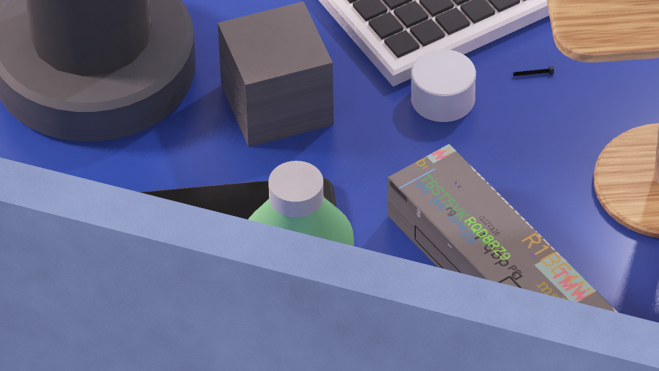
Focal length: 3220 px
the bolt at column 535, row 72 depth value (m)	2.03
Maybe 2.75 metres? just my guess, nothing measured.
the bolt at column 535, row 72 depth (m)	2.03
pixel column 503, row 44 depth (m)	2.05
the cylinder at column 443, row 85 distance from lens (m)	1.99
